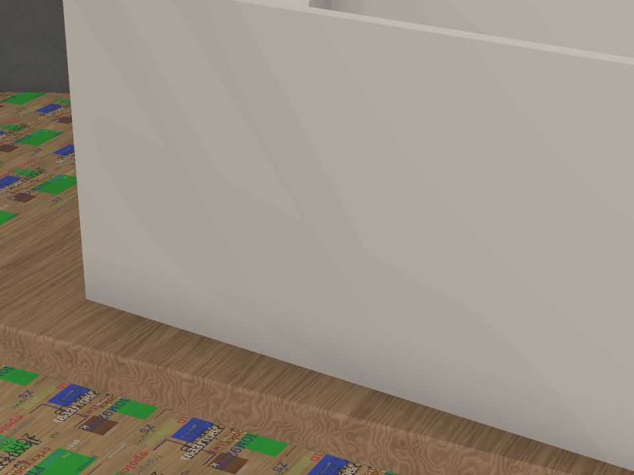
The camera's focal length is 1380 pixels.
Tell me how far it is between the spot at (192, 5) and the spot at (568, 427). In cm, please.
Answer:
The distance is about 31.6 cm.
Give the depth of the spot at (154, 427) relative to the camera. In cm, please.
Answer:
The camera is 216.2 cm from the spot at (154, 427).
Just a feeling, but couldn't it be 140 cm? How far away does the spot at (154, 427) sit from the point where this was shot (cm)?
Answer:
216.2 cm from the camera.
